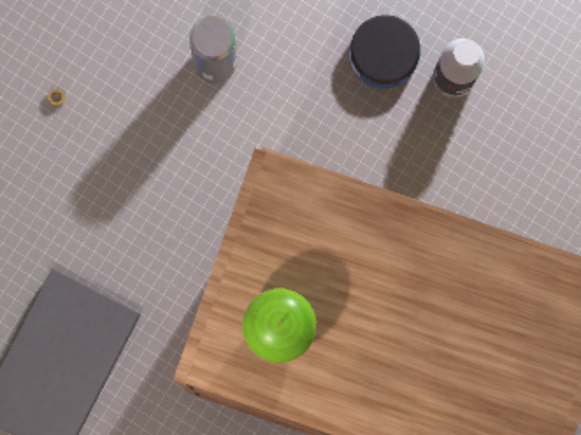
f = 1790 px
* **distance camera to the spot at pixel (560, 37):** 221 cm
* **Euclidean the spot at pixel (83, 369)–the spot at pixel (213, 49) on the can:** 41 cm
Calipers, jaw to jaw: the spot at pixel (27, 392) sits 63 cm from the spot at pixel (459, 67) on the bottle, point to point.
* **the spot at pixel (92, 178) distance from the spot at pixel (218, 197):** 15 cm
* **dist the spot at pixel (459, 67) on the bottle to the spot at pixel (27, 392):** 63 cm
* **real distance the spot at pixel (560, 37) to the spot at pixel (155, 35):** 49 cm
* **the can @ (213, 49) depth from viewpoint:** 205 cm
